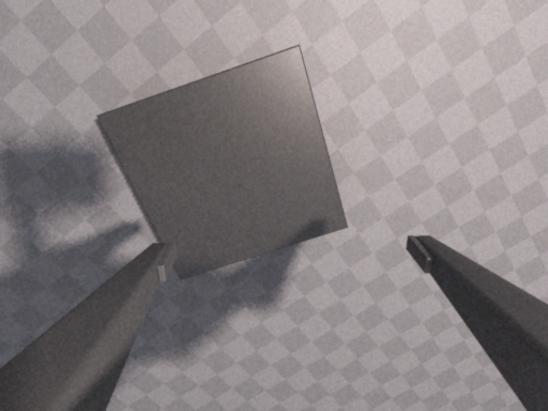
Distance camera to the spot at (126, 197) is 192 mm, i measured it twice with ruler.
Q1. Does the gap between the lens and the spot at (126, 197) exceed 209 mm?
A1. no

